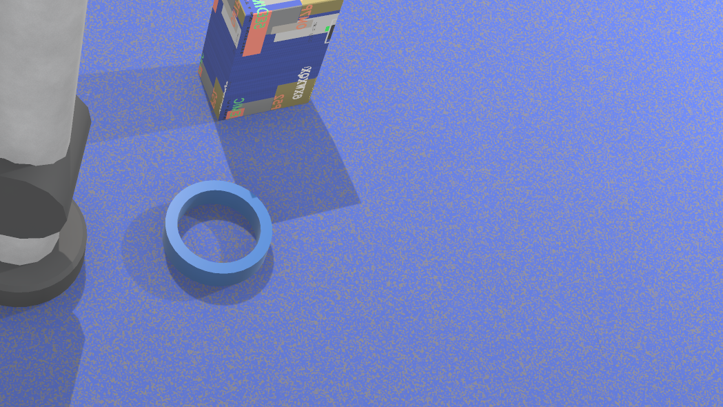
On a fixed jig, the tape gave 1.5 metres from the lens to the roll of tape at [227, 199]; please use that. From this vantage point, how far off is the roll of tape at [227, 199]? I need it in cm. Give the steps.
Distance ≈ 150.0 cm (as stated)
No estimate is needed, so the answer is 150.0 cm.
